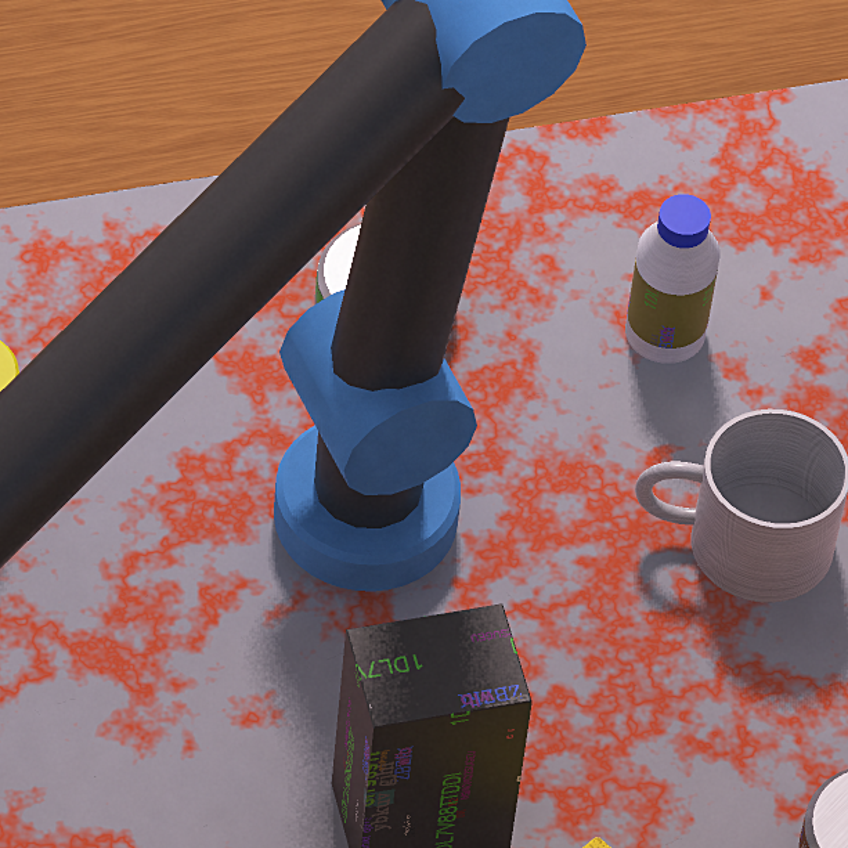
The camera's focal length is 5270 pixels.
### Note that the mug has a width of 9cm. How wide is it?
9cm wide.

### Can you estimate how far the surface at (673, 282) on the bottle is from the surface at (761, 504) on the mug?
I get 12cm.

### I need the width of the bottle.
4cm wide.

